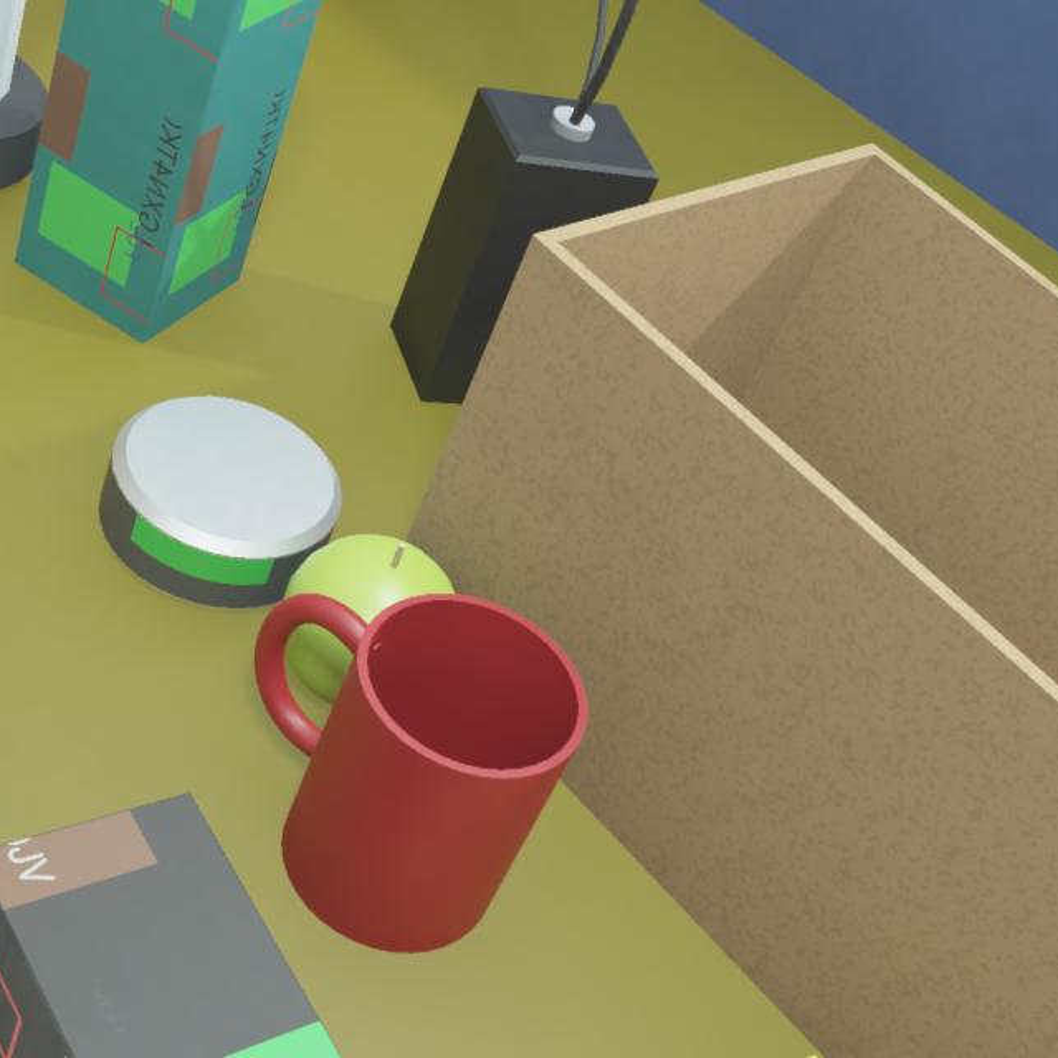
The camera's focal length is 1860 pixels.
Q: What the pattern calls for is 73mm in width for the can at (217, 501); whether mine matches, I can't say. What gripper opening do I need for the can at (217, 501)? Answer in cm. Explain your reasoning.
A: Distance from the camera ≈ 66.3 cm
Endpoints: (108, 466), (328, 539)
Apparent span = sqrt((328 - 108)^2 + (539 - 466)^2) = 232 px
Physical span = distance from the camera * apparent span / focal length = 66.3 * 232 / 1860 = 8.3 cm
